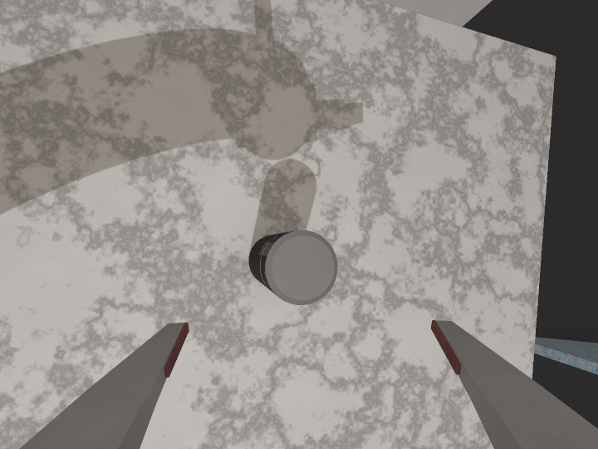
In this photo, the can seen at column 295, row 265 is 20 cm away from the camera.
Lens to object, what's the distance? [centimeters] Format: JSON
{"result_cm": 20}
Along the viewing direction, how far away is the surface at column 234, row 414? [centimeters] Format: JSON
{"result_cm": 29.1}
